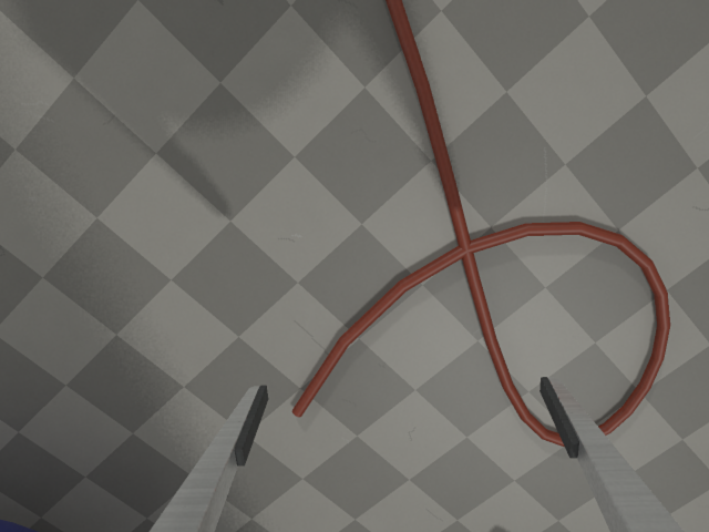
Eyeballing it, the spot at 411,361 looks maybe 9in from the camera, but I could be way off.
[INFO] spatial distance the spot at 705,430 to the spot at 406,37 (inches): 7.4
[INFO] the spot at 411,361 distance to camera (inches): 7.8
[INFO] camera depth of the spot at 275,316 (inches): 7.6
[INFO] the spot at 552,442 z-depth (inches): 8.1
